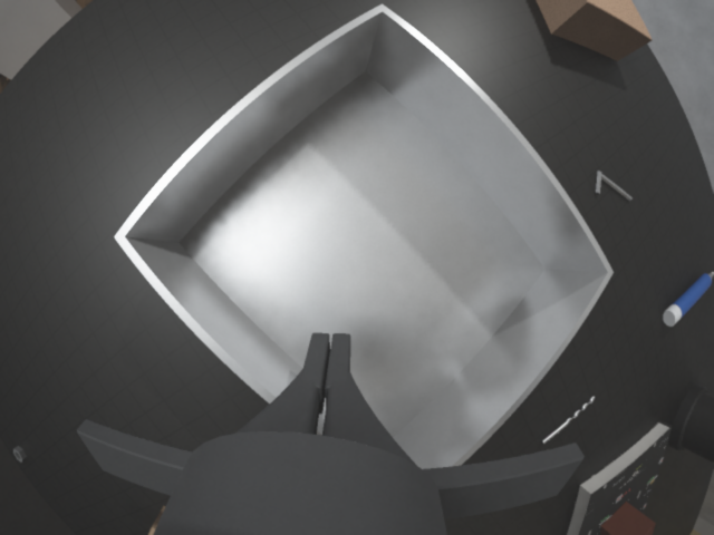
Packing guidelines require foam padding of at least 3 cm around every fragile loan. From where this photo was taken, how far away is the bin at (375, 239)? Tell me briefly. It's roughly 15.8 cm from the lens.
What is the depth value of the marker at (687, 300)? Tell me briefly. The depth is 18.5 cm.
